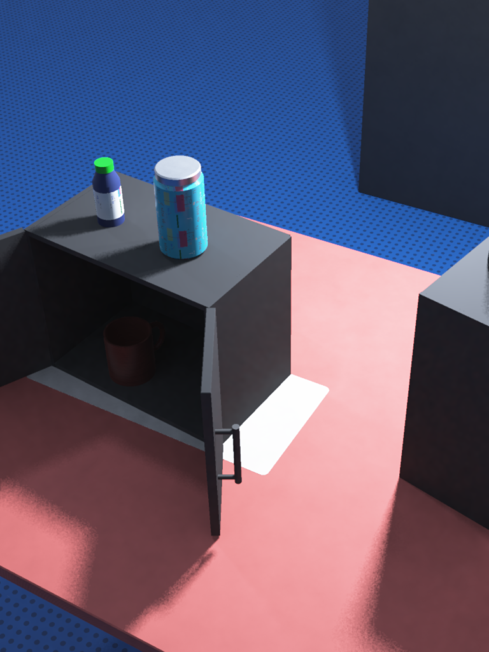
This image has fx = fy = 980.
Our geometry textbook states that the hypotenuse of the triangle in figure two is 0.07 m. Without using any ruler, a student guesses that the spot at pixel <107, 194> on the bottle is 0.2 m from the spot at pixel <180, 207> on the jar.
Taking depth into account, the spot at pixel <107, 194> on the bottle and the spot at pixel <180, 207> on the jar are 0.17 m apart.
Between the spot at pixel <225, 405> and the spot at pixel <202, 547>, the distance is 0.24 m.
